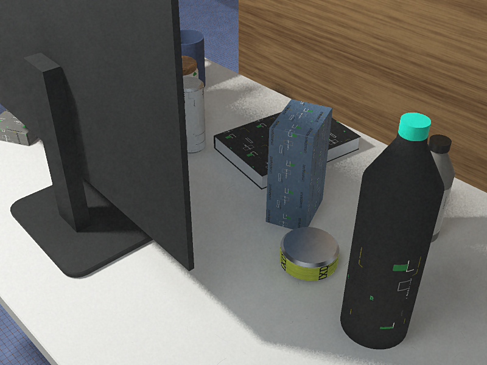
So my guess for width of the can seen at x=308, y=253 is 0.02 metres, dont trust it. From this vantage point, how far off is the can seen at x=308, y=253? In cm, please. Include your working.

Real span ≈ 8.2 cm
Endpoints: (280, 252), (338, 255)
Span in the image = sqrt((338 - 280)^2 + (255 - 252)^2) = 58 px
Focal length ≈ 600 px
Depth = focal length * real span / span in the image = 600 * 8.2 / 58 = 84.8 cm
